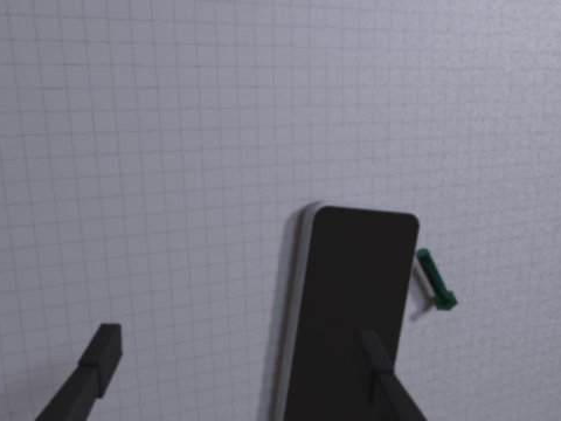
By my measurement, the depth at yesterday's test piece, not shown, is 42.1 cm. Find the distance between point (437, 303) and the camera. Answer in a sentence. The range from the camera to point (437, 303) is 28.3 cm.
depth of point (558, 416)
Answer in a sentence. Along the camera's viewing axis, point (558, 416) is 35.7 cm out.
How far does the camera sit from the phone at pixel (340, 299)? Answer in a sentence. Along the camera's viewing axis, the phone at pixel (340, 299) is 25.3 cm out.
